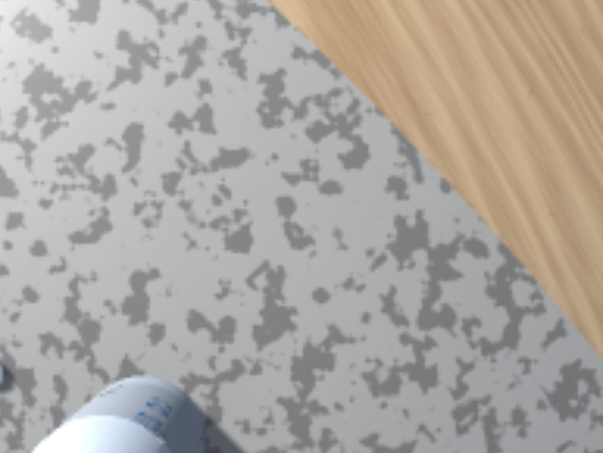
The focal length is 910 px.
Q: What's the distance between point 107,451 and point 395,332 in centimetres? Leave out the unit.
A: 13.7
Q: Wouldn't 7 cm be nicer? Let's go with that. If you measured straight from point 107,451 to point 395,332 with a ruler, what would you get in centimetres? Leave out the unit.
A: 13.7
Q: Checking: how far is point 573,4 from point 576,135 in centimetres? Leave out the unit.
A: 5.2
